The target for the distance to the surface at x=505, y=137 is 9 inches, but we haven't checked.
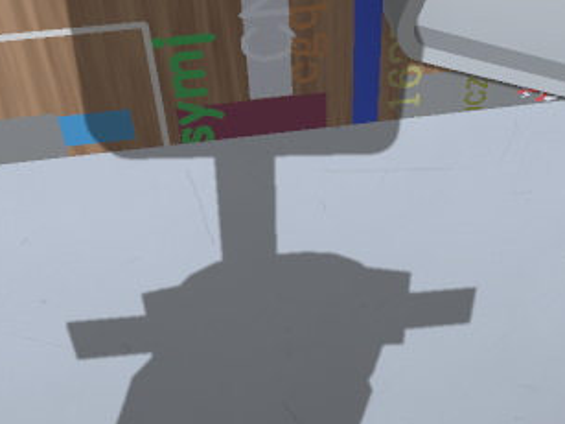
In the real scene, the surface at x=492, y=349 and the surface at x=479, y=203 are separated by 3 inches, point to point.
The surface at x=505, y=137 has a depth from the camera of 8.2 inches.
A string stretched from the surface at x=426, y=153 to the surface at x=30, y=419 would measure 6.4 inches.
